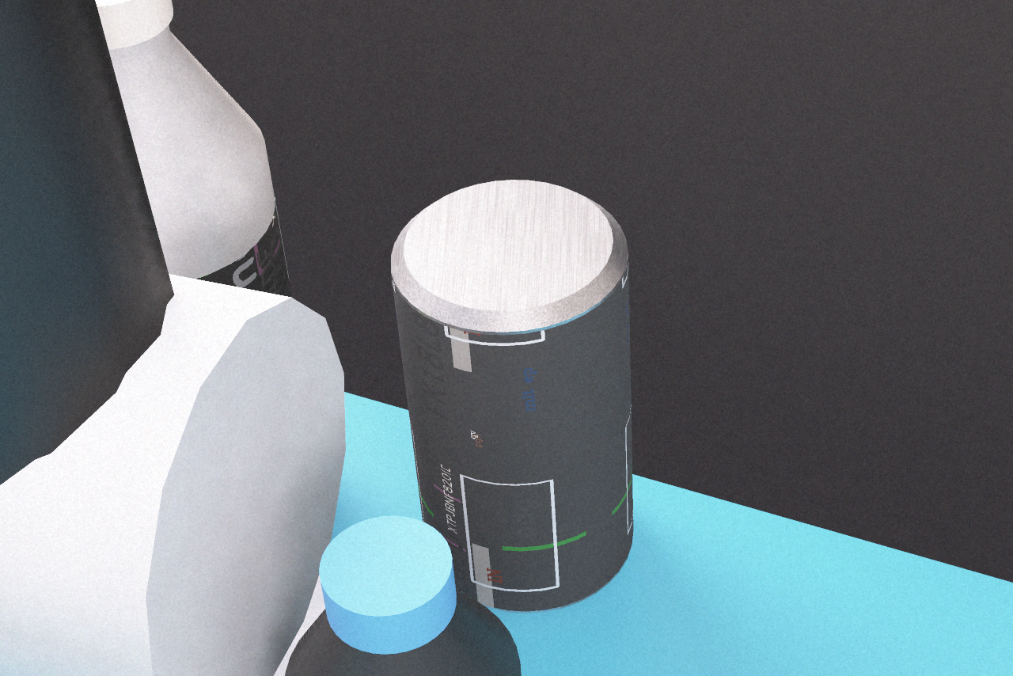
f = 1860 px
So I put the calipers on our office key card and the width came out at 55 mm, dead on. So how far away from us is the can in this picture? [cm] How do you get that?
Actual size: about 6.4 cm
Opposite edges: (407, 398), (630, 394)
Size in the image = sqrt((630 - 407)^2 + (398 - 394)^2) = 223 px
Depth = focal length * actual size / size in the image = 1860 * 6.4 / 223 = 53.4 cm
